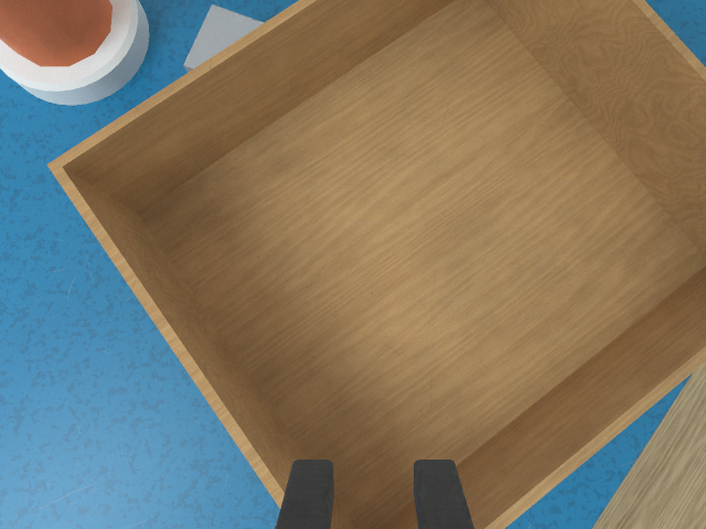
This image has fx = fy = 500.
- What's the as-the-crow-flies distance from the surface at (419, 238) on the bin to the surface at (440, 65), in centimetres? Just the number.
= 11.1
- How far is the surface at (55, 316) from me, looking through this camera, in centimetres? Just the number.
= 28.5
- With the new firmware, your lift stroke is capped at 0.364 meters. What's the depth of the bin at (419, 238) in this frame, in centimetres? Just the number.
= 29.2
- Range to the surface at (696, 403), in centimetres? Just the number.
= 91.2
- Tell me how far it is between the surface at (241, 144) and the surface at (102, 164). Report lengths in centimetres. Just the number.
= 8.9
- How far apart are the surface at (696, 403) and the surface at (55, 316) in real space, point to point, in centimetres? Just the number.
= 103.7
